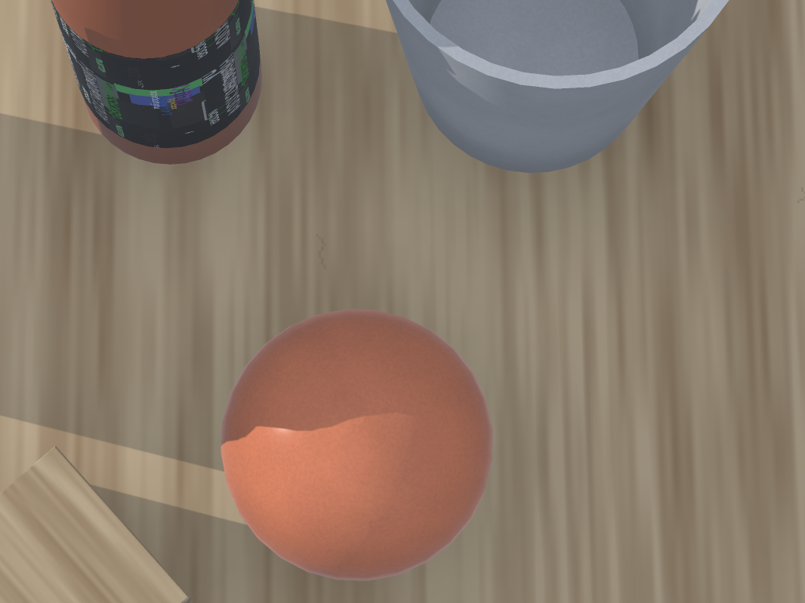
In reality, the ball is 6.5 cm wide.
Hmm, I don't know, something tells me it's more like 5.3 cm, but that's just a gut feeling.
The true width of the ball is 6.5 cm.
